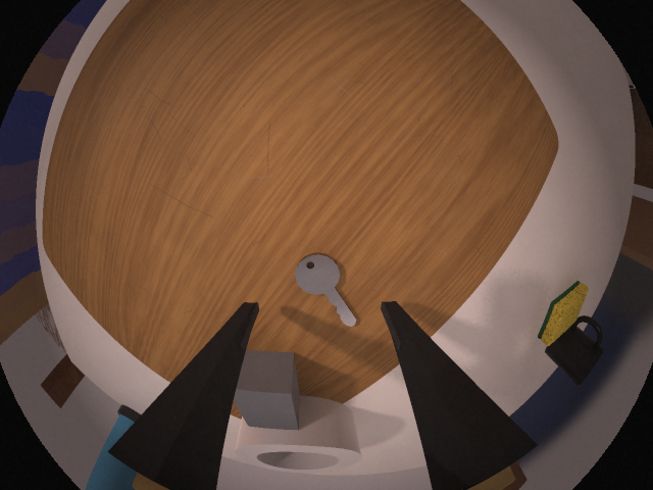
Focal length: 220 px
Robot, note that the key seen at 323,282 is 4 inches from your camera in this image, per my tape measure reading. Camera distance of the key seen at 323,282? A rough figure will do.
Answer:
The camera is 4 inches from the key seen at 323,282.
